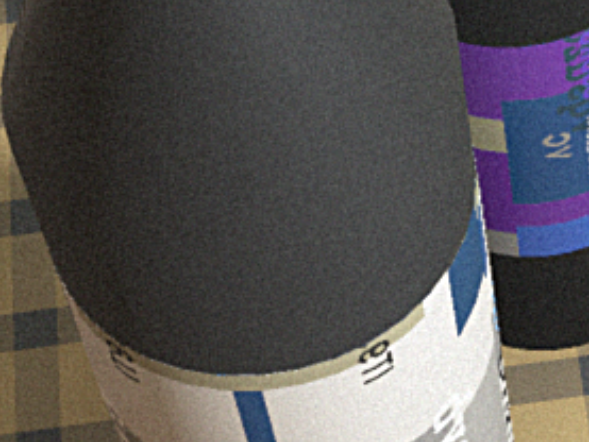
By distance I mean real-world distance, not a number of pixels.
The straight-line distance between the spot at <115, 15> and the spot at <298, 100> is 3.1 centimetres.
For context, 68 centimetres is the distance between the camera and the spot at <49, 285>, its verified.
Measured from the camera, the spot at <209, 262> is 45.2 centimetres away.
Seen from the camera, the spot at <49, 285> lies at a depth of 68 centimetres.
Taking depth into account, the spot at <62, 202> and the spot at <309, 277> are 4.1 centimetres apart.
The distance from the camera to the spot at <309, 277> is 45.9 centimetres.
